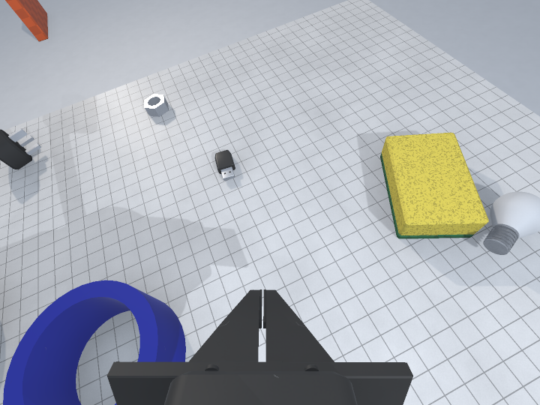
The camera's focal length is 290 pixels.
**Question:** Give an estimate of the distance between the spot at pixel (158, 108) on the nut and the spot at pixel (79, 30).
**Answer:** 94.6 inches

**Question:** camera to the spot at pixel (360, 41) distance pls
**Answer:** 15.6 inches

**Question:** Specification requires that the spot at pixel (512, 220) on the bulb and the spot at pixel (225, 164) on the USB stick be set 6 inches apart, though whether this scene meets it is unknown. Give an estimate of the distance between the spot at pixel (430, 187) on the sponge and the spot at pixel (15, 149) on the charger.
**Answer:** 17 inches

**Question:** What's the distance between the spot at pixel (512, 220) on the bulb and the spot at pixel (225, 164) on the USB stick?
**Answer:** 9.8 inches

